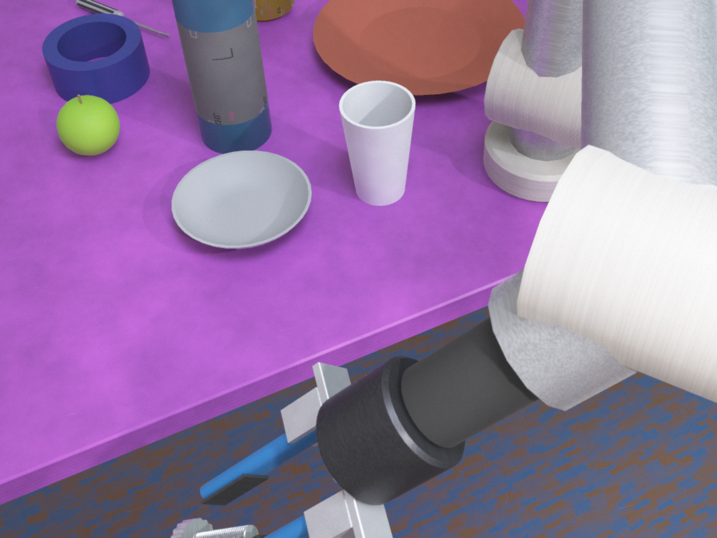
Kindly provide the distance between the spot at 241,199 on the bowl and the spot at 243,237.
Looks like 5.3 cm.
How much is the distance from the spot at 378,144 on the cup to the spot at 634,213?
I'd say 49.4 cm.
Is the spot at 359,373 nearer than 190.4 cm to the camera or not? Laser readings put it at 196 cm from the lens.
no
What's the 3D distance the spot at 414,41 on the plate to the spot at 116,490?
Straight line: 106.8 cm.
